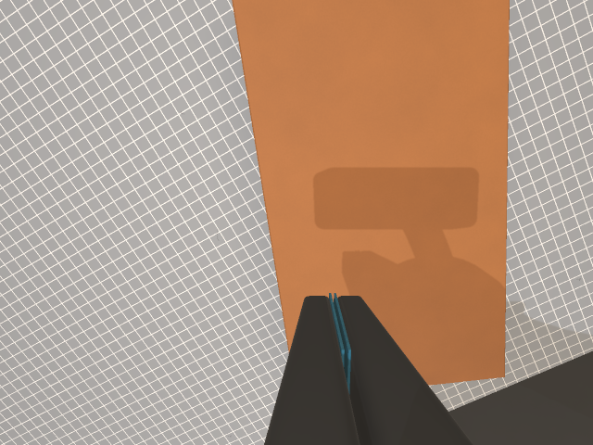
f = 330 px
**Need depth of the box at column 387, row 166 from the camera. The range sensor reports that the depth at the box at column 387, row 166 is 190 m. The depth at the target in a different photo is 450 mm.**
That 190 m doesn't fit this picture. I'd estimate 189 mm.

